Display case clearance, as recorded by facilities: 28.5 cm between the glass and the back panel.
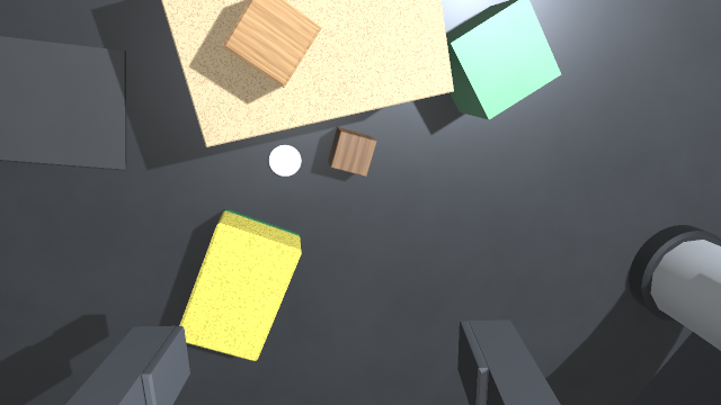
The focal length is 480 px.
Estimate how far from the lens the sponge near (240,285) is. Roughly 35 cm.
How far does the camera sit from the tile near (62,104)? Roughly 33.3 cm.
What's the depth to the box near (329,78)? Roughly 27.2 cm.
